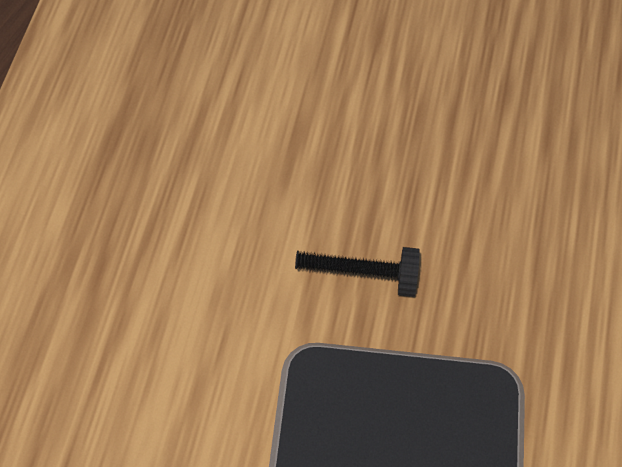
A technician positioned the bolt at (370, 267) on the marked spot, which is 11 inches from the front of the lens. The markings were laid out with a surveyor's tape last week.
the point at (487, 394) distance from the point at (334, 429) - 1.5 inches.
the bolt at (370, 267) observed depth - 11 inches.
